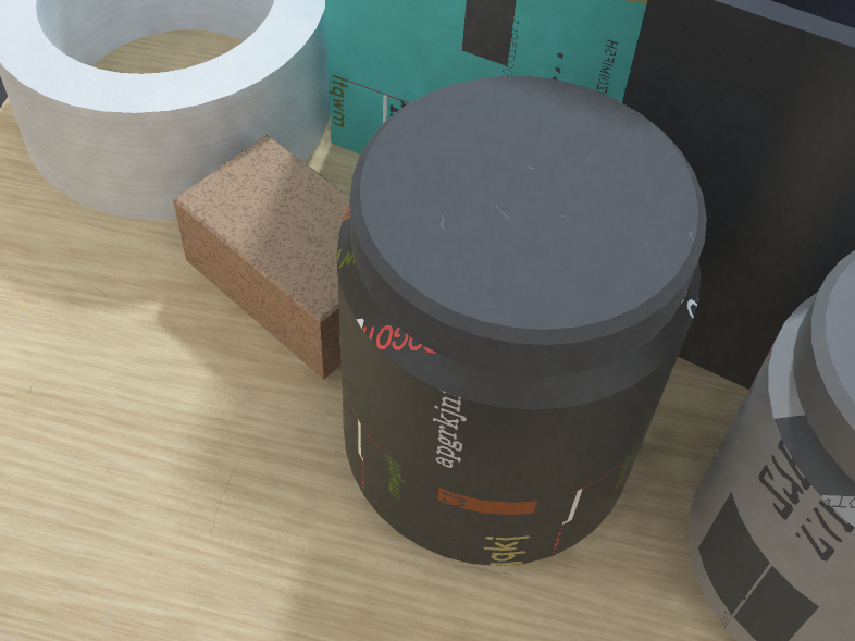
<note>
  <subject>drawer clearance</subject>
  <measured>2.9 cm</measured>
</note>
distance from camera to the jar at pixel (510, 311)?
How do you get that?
Physical span ≈ 7.0 cm
Edges: (338, 303), (685, 337)
Span in the image = sqrt((685 - 338)^2 + (337 - 303)^2) = 349 px
Focal length ≈ 1090 px
Depth = focal length * physical span / span in the image = 1090 * 7.0 / 349 = 21.9 cm
